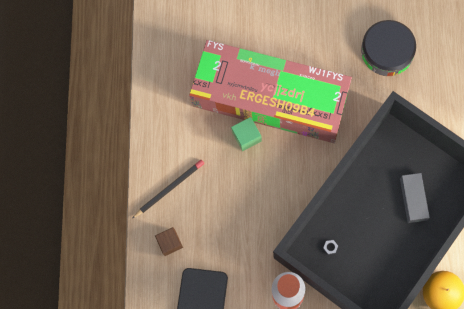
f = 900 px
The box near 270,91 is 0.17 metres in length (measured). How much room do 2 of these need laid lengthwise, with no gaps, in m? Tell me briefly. It works out to 0.34 metres.
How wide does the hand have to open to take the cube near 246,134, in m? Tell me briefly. 0.03 metres wide.
